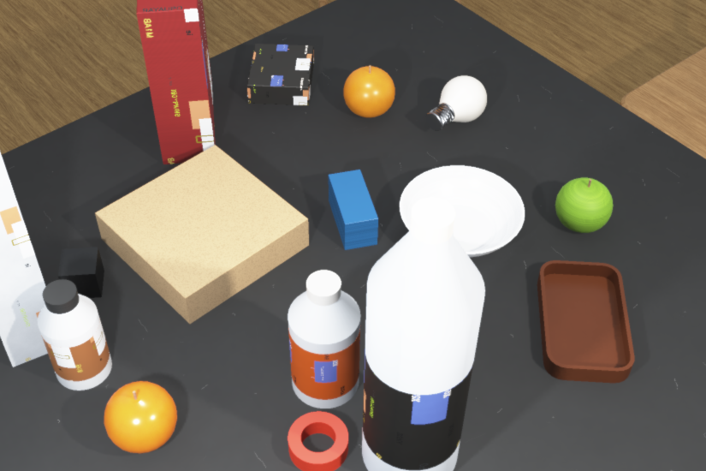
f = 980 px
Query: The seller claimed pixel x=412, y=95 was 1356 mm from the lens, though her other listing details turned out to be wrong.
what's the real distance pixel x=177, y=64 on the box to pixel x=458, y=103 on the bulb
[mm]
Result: 338 millimetres
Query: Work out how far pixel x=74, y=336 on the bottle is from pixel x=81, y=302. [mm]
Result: 32 millimetres
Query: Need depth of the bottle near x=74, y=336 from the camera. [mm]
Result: 889 millimetres
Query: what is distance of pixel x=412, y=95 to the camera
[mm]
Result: 1259 millimetres
